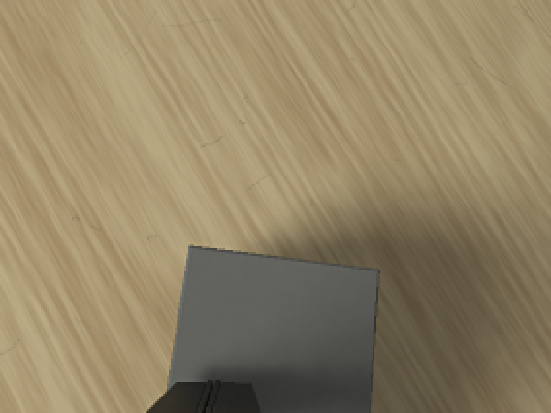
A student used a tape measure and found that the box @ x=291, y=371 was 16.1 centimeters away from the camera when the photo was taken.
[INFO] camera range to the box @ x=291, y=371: 16.1 centimeters
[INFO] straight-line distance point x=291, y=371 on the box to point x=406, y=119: 14.4 centimeters
